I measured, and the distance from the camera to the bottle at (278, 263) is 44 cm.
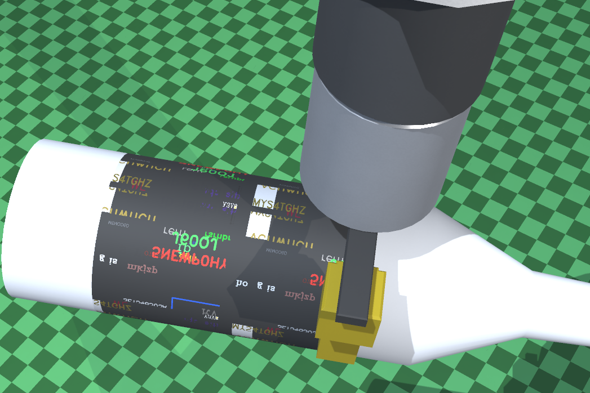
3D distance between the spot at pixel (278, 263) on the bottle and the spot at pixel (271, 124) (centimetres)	191
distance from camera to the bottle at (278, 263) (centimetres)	44
